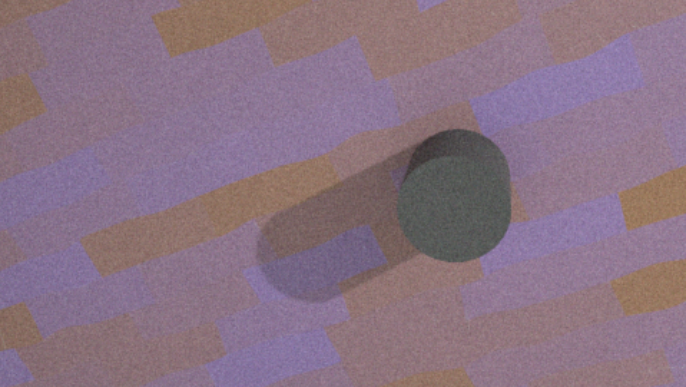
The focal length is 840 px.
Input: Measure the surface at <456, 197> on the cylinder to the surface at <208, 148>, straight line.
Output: 0.119 meters
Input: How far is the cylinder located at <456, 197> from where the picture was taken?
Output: 0.324 meters
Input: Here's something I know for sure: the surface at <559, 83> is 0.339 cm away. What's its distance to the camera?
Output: It looks closer to 0.339 meters, so I'd double-check that 0.339 cm.
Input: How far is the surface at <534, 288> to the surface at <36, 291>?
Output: 0.242 meters
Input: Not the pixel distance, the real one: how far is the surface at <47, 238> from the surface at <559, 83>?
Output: 0.249 meters
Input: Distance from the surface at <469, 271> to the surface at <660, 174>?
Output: 0.093 meters
